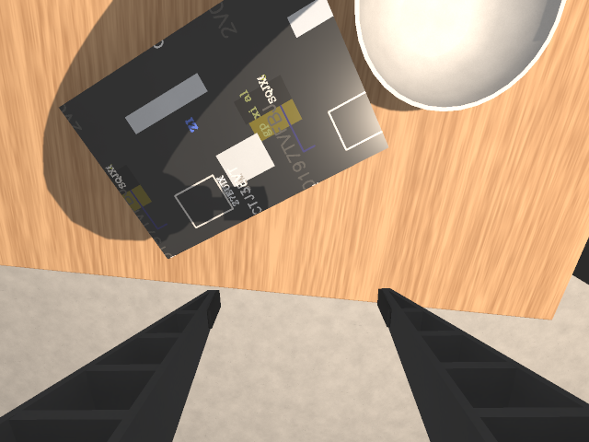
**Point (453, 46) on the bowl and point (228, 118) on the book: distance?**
192 millimetres

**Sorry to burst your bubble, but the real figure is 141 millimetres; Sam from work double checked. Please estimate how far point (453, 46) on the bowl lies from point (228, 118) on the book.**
141 millimetres

